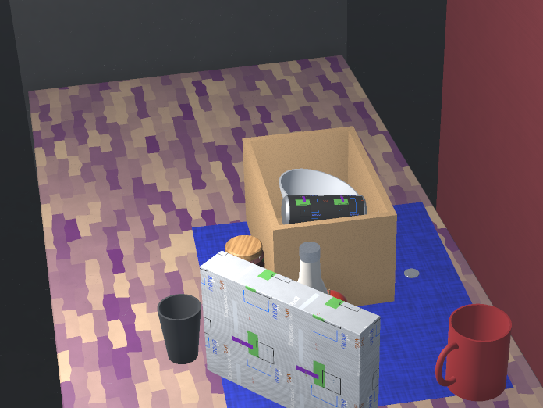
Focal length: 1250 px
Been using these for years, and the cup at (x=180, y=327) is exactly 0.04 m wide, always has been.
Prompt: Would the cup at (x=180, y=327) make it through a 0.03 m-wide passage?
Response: No

